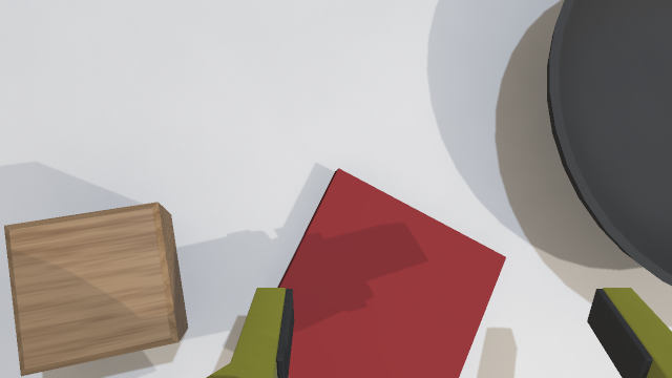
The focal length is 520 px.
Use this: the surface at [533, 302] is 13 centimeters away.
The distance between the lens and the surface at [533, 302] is 13 centimeters.
